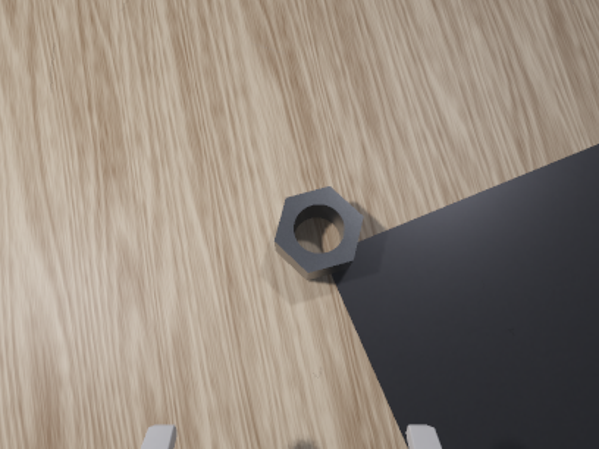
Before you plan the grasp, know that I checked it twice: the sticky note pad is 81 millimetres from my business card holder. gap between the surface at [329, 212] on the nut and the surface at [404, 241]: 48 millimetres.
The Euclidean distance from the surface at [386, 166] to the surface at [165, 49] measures 156 millimetres.
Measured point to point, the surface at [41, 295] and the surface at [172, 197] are 91 millimetres apart.
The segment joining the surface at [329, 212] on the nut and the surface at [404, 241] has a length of 48 millimetres.
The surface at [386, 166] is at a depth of 274 millimetres.
